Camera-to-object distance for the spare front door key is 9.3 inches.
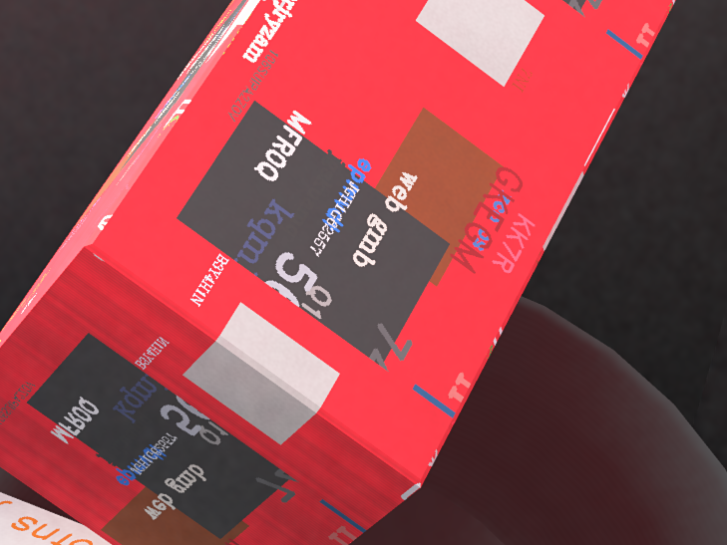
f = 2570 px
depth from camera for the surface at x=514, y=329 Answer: about 22.3 inches
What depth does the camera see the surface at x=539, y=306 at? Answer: about 22.3 inches
